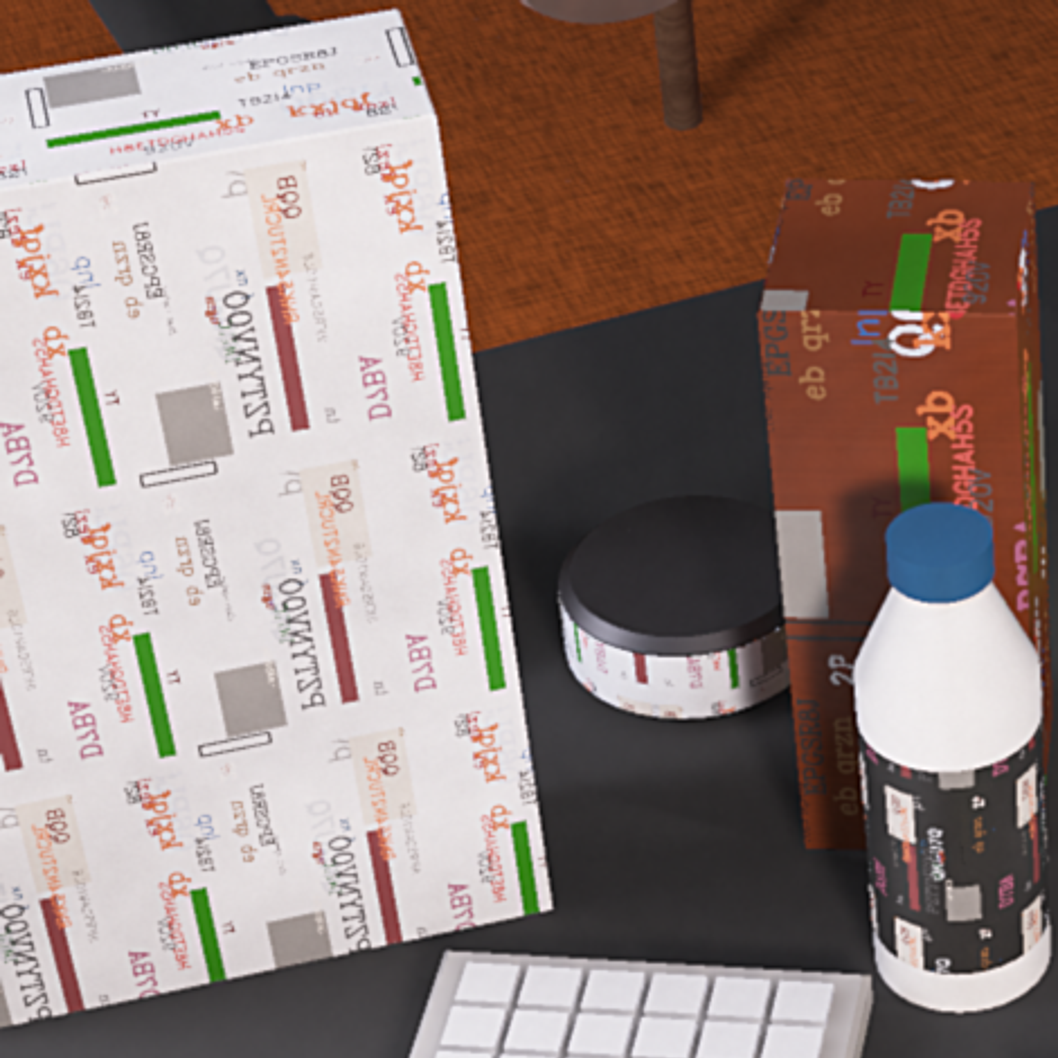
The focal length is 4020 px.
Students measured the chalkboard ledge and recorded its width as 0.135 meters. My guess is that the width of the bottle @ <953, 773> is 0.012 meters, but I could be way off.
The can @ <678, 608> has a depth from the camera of 1.303 meters.
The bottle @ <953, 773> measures 0.053 meters across.
